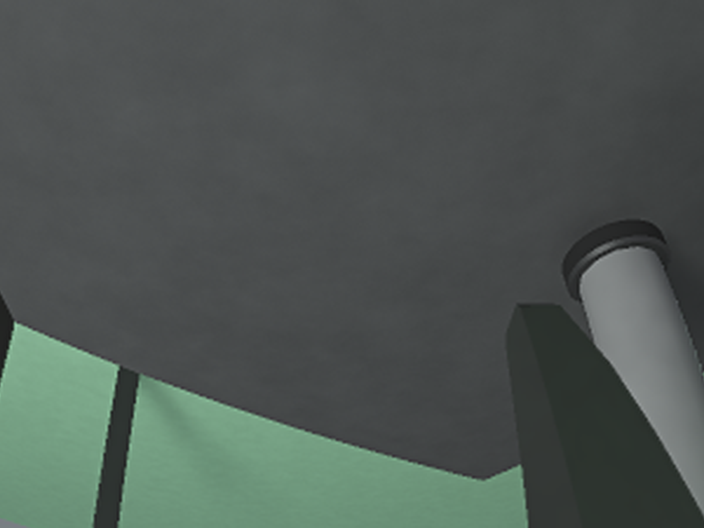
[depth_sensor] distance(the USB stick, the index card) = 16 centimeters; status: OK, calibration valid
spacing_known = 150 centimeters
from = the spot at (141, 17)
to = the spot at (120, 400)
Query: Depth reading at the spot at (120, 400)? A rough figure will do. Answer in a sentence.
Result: In camera coordinates, the spot at (120, 400) has a depth of 161 centimeters.
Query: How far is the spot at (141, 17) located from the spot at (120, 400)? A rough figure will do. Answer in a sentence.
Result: The spot at (141, 17) and the spot at (120, 400) are 150 centimeters apart.
